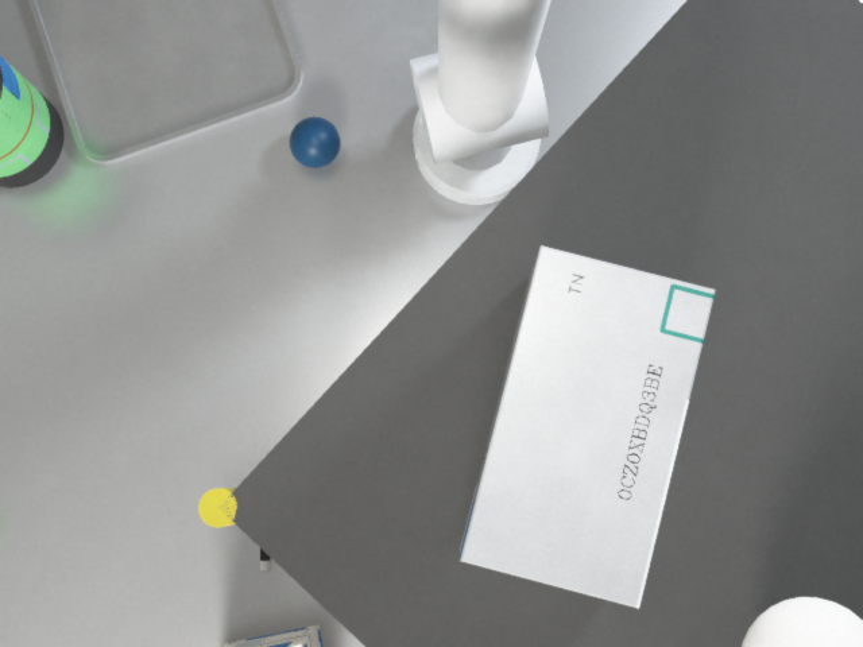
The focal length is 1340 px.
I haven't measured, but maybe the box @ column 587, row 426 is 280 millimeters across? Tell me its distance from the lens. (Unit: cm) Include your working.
Real size ≈ 6.9 cm
Opposite edges: (497, 404), (675, 448)
Size in pixels = √((675 − 497)² + (448 − 404)²) = 183 px
Depth = focal length × real size ÷ size in pixels = 1340 × 6.9 ÷ 183 = 50.5 cm
